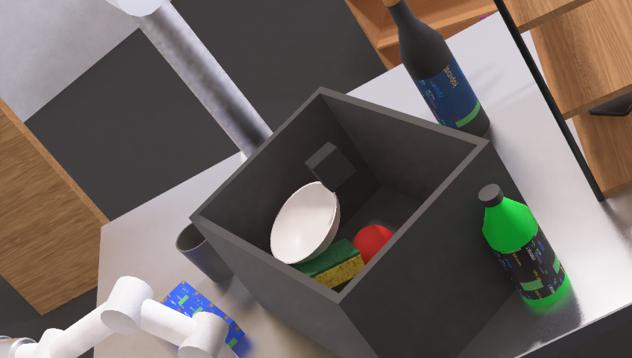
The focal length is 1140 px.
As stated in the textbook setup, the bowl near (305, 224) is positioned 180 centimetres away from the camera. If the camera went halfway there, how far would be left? 90 centimetres
